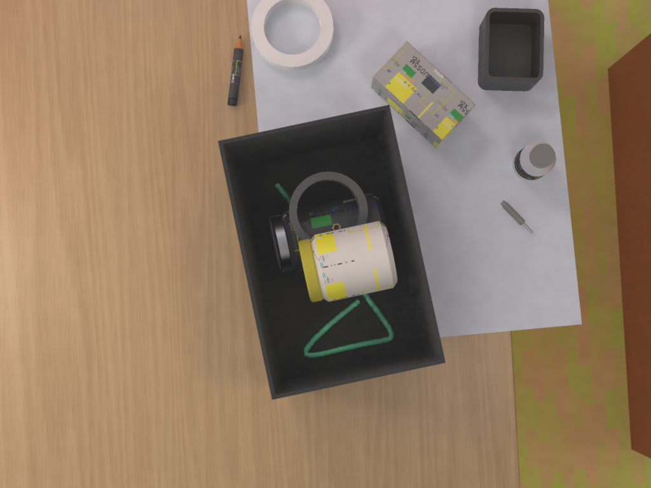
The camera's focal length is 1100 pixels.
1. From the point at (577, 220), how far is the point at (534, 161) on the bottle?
2.8 ft.
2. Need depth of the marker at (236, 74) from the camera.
4.8 ft.
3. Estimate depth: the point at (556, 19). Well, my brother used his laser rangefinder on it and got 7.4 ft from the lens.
7.4 ft.
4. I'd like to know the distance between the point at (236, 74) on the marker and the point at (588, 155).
3.3 ft.
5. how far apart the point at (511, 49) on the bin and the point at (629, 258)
2.6 ft.
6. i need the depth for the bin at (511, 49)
4.9 ft.
